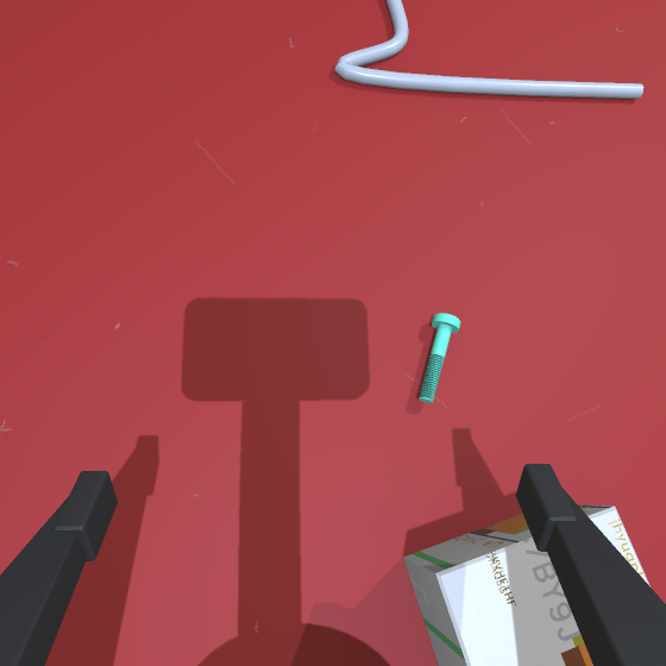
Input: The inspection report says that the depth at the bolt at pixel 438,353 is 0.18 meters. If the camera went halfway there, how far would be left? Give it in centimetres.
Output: 9 centimeters.
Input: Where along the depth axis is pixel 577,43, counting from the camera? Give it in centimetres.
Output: Approximately 23.7 centimeters.
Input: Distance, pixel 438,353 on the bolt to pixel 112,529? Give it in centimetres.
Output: Approximately 11.7 centimeters.
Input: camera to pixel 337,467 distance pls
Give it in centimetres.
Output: Approximately 17.3 centimeters.
